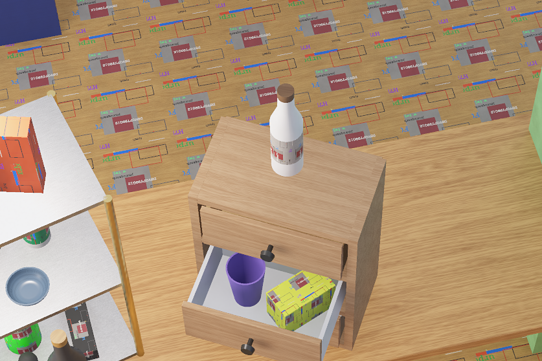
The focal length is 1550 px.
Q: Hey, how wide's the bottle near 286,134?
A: 0.06 m
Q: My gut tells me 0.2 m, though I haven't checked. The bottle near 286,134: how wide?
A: 0.06 m
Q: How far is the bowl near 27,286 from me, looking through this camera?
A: 2.92 m
